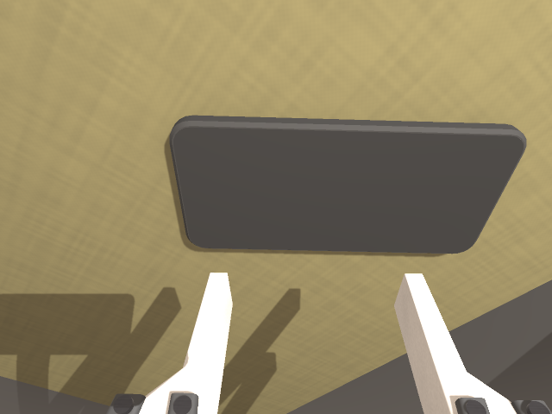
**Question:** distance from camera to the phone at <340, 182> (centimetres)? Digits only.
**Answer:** 15.2

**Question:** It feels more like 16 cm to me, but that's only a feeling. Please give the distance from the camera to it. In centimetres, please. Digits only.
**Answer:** 15.2

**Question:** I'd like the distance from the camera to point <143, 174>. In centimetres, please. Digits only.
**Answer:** 16

